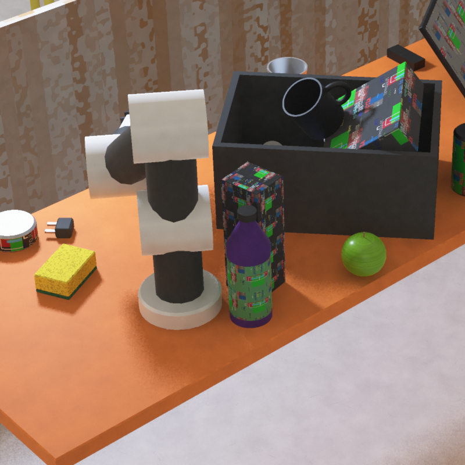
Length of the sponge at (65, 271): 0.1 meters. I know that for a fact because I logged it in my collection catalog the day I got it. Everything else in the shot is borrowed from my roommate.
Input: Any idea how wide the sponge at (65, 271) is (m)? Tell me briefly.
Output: 0.07 meters
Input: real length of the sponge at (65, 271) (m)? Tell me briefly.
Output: It's 0.1 meters long.
